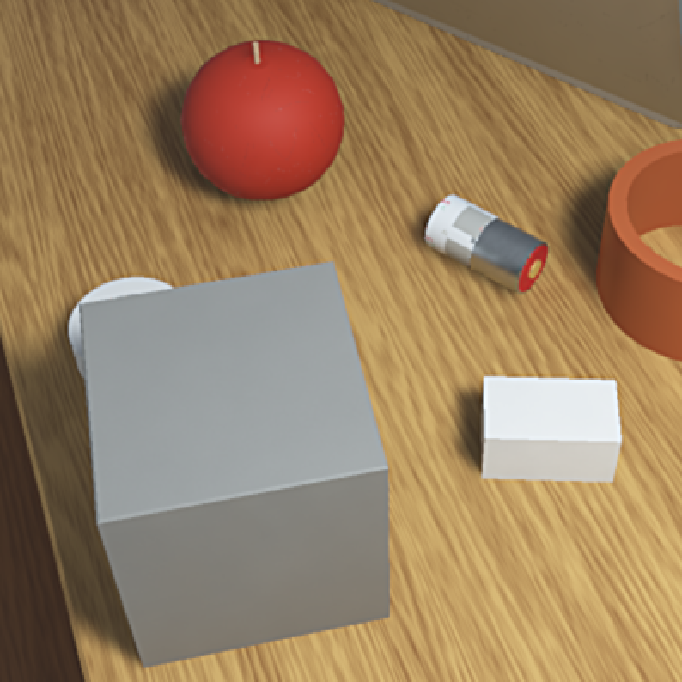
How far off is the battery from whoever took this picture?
about 57.3cm

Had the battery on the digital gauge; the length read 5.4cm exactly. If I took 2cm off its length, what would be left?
3.4cm

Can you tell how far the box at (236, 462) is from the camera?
about 40.2cm

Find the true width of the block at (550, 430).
about 5.2cm

